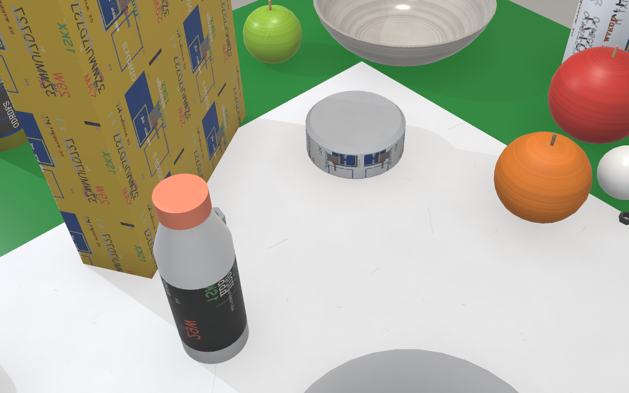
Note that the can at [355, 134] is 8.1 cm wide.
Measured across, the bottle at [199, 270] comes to 4.3 cm.
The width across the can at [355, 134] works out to 8.1 cm.
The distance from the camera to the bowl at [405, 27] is 70.3 cm.
